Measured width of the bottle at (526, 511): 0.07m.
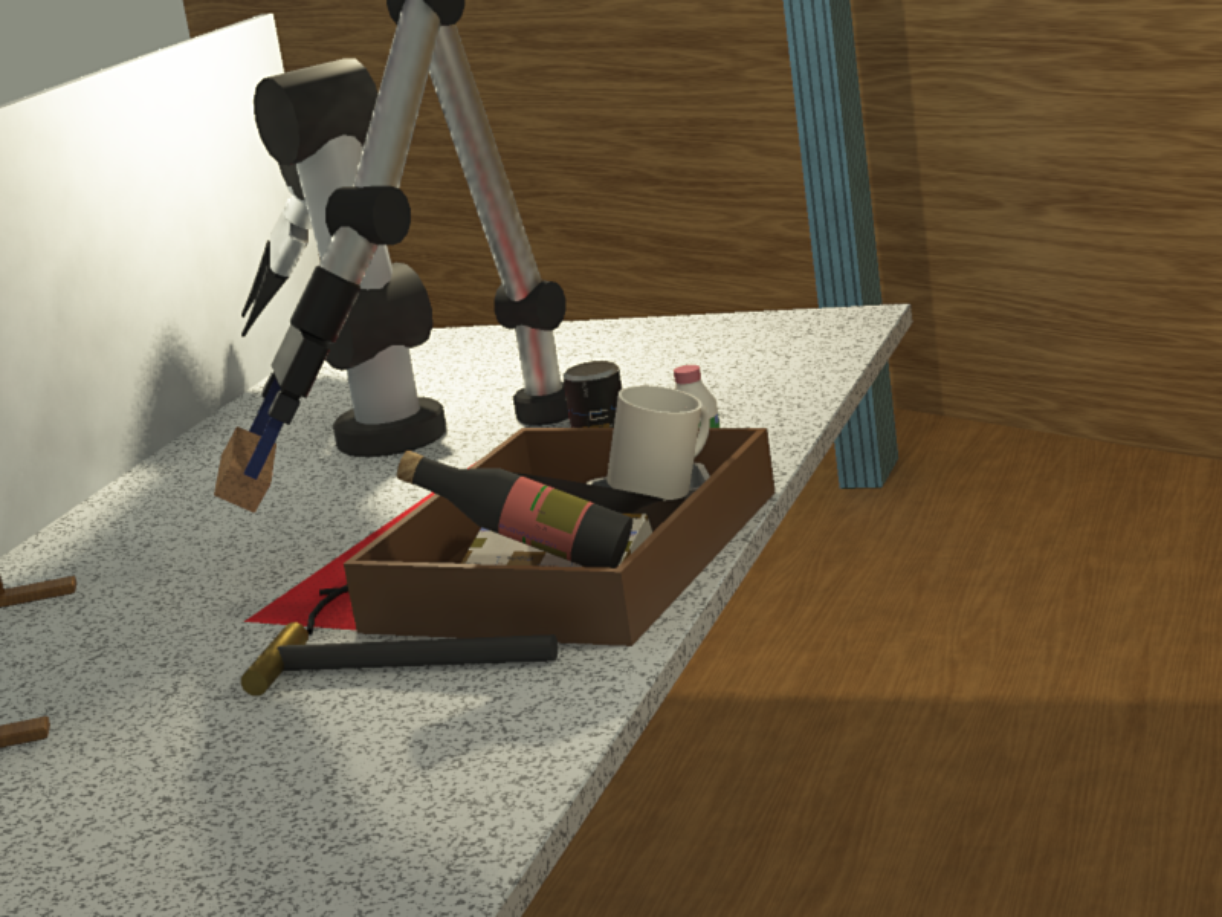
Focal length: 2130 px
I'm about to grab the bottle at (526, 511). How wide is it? 0.07m
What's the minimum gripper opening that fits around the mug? approximately 0.11m
